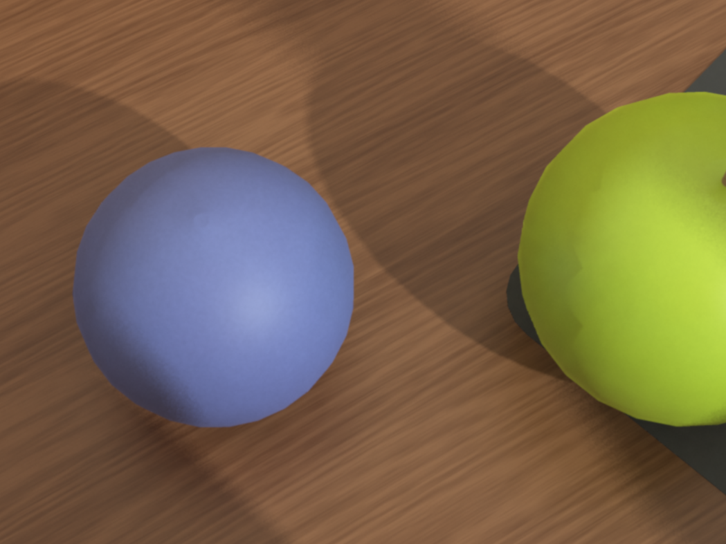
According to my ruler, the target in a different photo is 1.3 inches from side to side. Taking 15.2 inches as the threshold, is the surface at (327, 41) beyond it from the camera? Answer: No
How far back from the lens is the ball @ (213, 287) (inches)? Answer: About 9.2 inches
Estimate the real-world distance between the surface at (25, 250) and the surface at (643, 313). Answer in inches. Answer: About 5.8 inches
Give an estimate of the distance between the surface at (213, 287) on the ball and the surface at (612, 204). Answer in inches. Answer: About 3 inches
